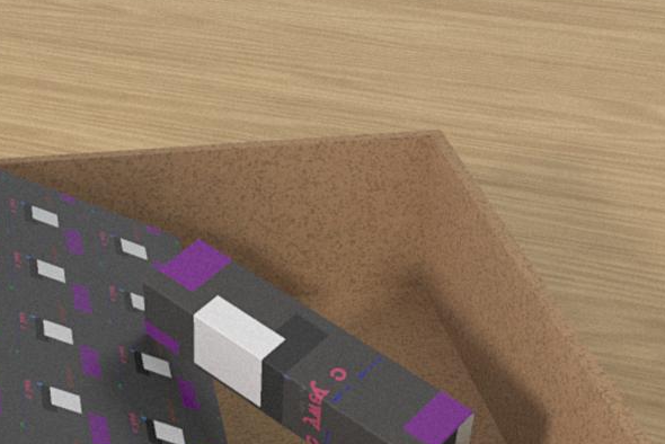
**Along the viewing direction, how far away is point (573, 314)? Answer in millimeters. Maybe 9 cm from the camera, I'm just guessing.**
1138

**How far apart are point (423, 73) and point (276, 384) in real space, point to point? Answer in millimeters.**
745

